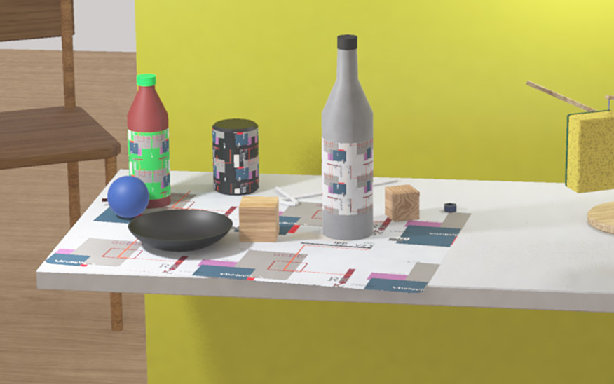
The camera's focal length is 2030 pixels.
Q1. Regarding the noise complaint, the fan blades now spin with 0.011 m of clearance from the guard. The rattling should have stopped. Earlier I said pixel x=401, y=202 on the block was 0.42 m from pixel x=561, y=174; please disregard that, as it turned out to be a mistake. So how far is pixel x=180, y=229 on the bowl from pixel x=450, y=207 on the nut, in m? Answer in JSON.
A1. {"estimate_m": 0.42}

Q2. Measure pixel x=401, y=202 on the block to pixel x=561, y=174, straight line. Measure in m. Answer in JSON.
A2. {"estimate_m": 0.49}

